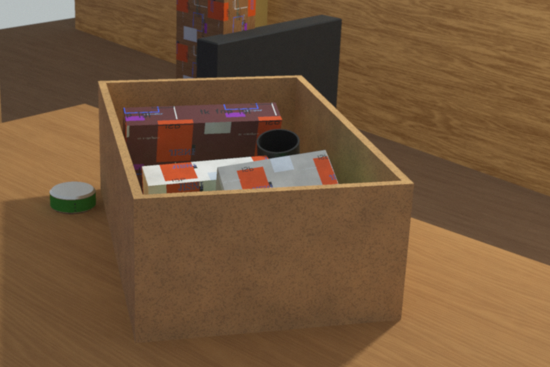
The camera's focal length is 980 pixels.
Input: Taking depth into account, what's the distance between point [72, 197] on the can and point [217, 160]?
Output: Roughly 0.34 metres.
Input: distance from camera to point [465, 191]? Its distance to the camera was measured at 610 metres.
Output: That 610 metres doesn't fit this picture. I'd estimate 4.09 metres.
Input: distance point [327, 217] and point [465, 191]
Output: Estimated: 2.79 metres.
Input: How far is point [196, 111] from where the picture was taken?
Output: About 1.75 metres.
